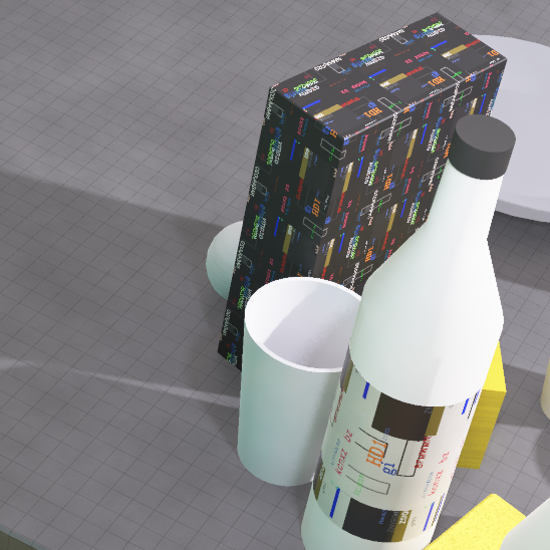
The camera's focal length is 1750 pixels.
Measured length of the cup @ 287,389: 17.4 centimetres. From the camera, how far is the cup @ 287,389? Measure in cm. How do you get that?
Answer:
True size = 17.4 cm (from the question)
Opposite edges: (257, 477), (310, 277)
Apparent size = sqrt((310 - 257)**2 + (477 - 277)**2) = 207 px
Distance from the camera = focal length * true size / apparent size = 1750 * 17.4 / 207 = 147.1 cm
